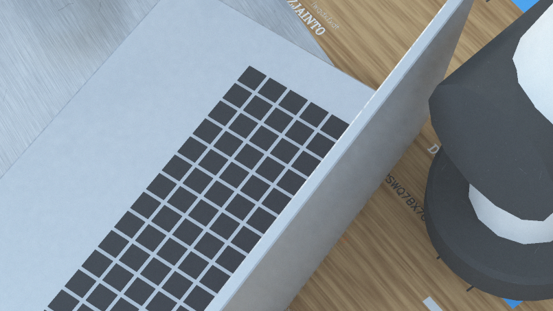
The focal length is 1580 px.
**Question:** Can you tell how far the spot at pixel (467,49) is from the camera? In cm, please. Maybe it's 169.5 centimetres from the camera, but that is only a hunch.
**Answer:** 122.5 cm

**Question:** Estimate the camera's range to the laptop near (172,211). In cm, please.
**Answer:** 114.1 cm

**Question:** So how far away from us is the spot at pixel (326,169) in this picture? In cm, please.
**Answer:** 92.4 cm

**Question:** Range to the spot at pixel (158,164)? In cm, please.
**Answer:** 116.1 cm

